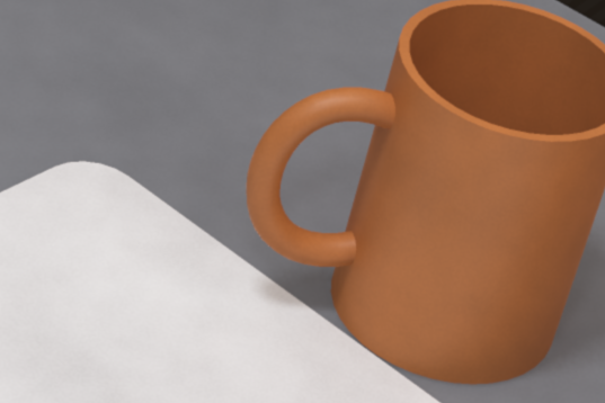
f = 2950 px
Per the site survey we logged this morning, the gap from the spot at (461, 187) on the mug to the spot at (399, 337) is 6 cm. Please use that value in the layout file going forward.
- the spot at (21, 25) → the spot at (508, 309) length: 22 cm
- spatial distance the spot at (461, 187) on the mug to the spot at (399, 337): 6 cm
